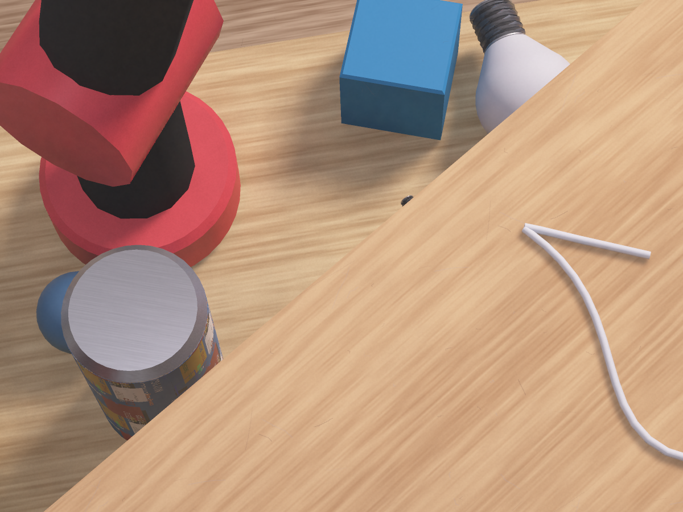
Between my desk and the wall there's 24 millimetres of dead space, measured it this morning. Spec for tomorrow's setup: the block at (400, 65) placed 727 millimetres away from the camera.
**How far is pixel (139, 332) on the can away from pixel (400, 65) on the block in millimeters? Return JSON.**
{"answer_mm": 219}

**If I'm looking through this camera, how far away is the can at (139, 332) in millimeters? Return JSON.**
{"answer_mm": 711}

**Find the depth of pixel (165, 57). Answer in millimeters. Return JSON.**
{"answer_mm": 679}

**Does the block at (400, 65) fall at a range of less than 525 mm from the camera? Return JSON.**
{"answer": false}

